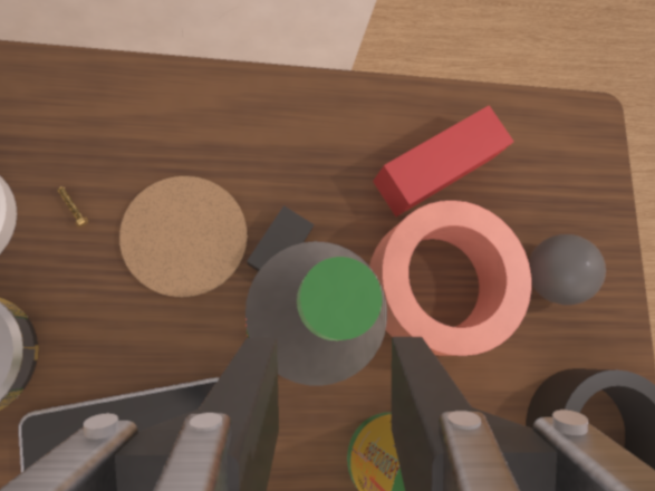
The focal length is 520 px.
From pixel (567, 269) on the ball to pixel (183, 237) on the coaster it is 29.2 cm.
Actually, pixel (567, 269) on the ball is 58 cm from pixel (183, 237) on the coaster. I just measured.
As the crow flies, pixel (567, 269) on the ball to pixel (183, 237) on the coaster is 58 cm.
